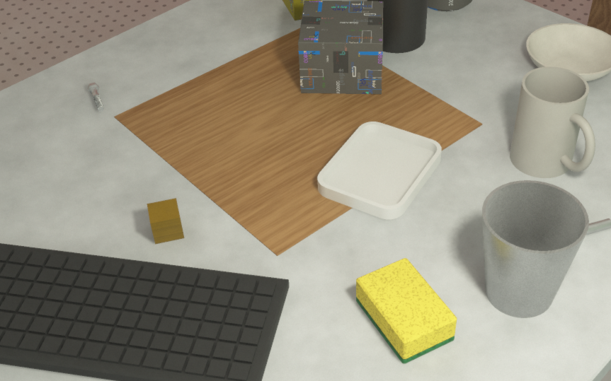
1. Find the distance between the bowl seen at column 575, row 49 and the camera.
I'd say 105.7 centimeters.
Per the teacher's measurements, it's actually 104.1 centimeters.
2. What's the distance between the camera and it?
Depth: 104.1 centimeters.
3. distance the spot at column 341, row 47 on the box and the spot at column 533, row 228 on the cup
Straight line: 33.4 centimeters.
